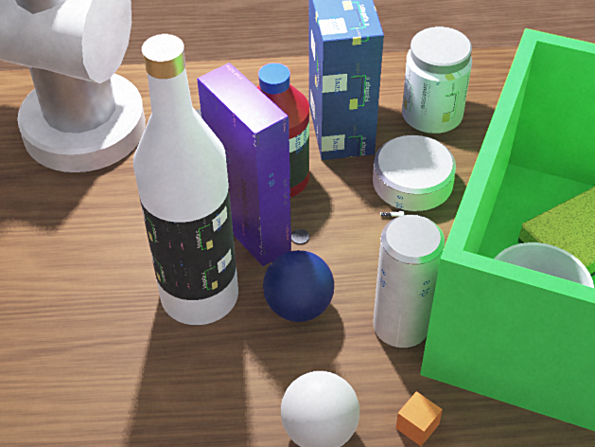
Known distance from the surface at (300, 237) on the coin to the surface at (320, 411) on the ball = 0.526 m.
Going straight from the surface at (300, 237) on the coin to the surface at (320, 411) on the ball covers 0.526 m.
